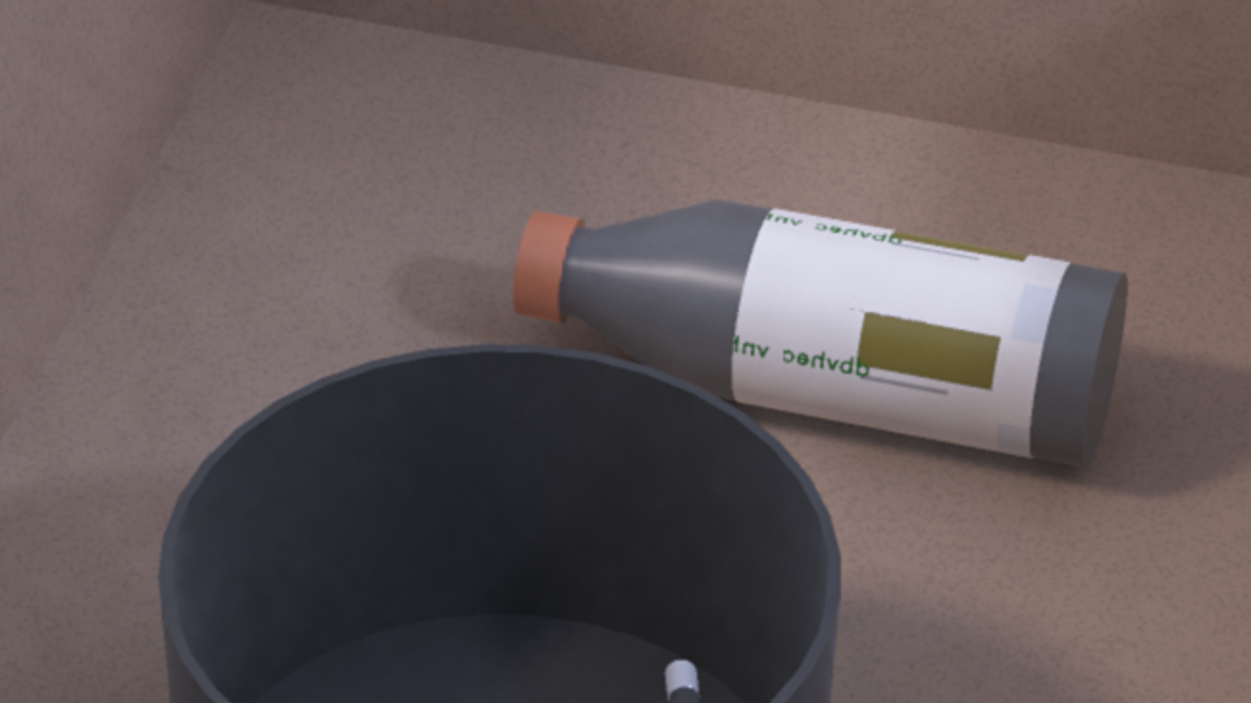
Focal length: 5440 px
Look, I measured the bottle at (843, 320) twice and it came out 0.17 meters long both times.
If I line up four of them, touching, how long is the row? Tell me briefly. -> That would be 0.68 meters.
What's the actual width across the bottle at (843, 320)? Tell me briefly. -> 0.05 meters wide.
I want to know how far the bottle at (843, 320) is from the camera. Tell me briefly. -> 1.5 meters from the camera.
